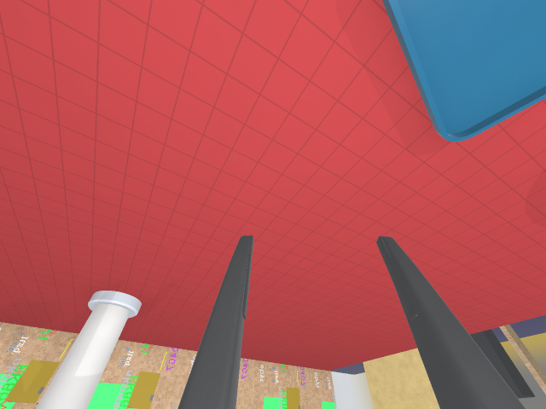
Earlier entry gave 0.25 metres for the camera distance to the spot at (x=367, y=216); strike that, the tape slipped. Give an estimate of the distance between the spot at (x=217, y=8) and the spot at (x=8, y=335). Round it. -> ~0.86 metres.
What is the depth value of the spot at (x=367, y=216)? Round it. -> ~0.27 metres.
